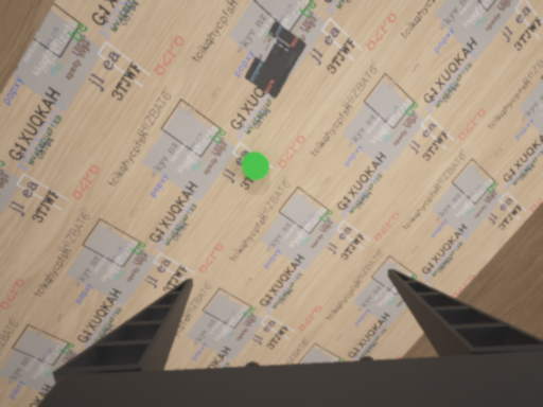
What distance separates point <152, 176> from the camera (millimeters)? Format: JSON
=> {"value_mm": 441}
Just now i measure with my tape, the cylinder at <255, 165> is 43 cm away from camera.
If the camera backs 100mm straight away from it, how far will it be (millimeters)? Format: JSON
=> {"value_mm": 530}
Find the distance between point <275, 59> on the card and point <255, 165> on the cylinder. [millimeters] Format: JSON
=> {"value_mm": 151}
